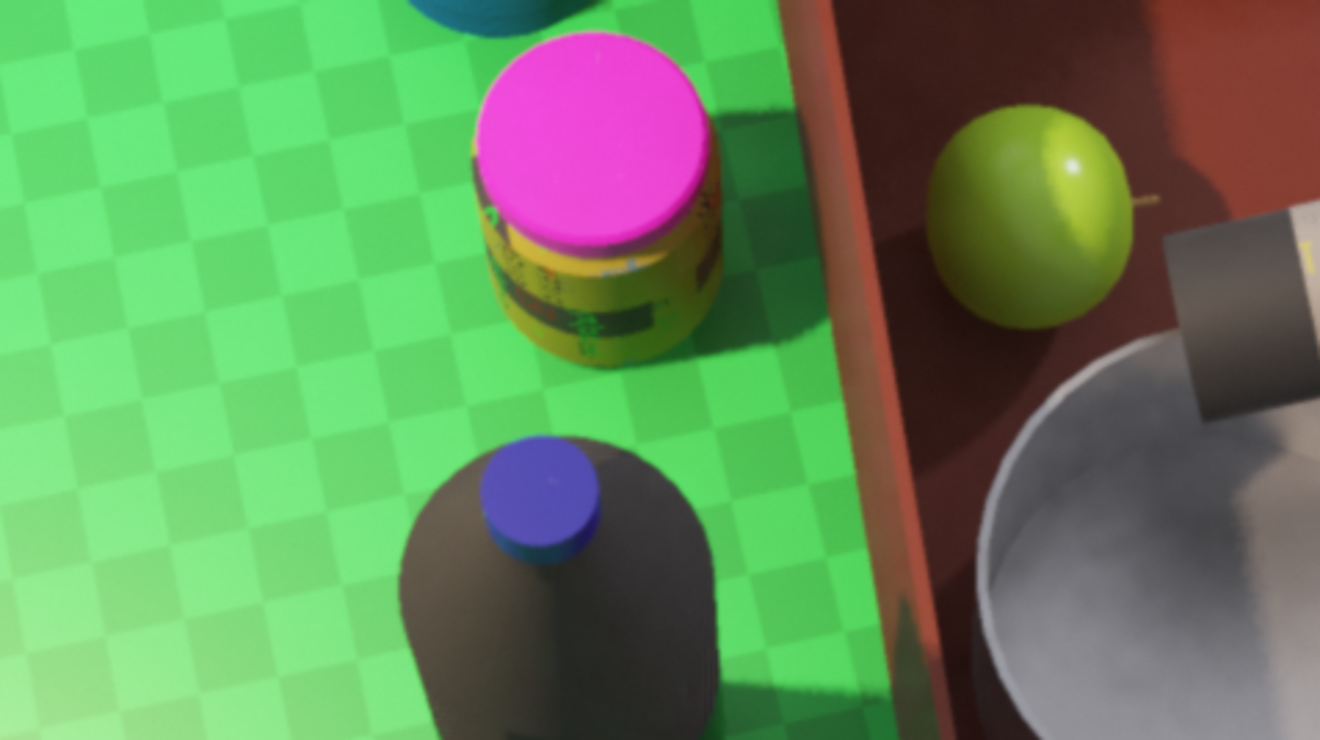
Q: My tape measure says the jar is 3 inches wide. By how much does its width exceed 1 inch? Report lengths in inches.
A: 2
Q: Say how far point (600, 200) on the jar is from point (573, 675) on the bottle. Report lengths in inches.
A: 9
